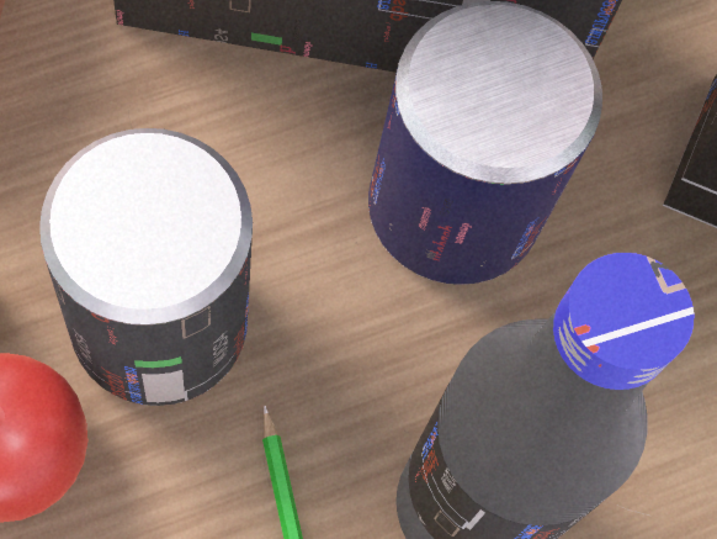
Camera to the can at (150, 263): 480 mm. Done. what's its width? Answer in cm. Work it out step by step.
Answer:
Depth ≈ 48.0 cm (as stated)
Endpoints: (47, 267), (249, 267)
Apparent size = 249 − 47 = 202 px
Focal length ≈ 1390 px
Actual size = depth × apparent size ÷ focal length = 48.0 × 202 ÷ 1390 = 7.0 cm
